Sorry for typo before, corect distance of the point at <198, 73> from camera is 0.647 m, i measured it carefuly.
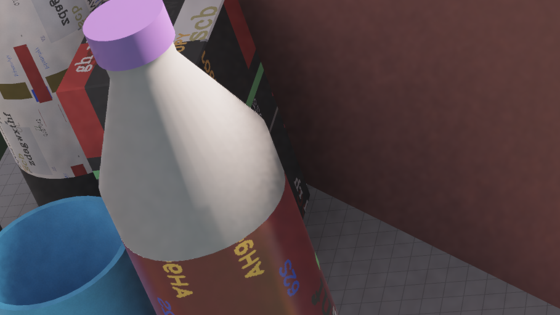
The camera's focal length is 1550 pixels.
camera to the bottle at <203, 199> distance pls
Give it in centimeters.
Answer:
63.9
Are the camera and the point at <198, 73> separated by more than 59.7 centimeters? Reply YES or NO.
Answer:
YES
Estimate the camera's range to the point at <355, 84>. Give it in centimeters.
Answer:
80.1
